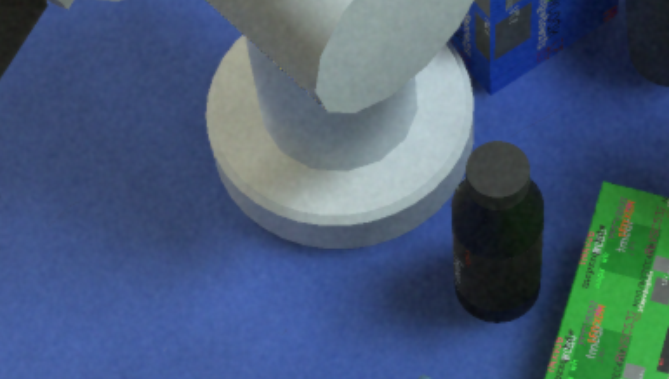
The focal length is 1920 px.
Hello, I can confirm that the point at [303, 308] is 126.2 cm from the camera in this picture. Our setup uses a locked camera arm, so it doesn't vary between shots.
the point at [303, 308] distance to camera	126.2 cm
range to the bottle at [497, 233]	114.3 cm
